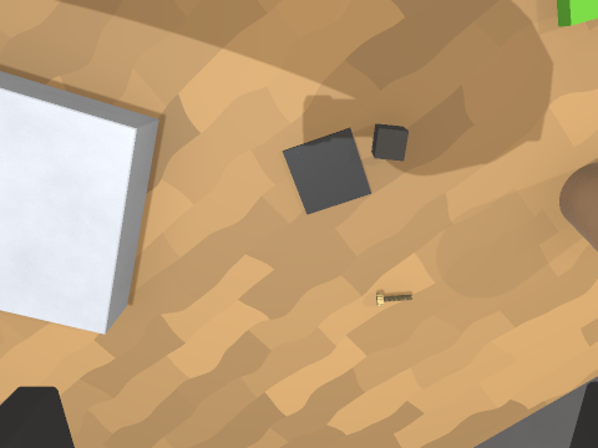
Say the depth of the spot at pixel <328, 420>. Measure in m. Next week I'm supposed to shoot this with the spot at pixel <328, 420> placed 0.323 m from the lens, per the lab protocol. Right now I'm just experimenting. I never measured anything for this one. 0.418 m
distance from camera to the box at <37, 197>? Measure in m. 0.301 m
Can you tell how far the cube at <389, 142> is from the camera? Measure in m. 0.296 m
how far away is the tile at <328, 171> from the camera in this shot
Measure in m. 0.323 m
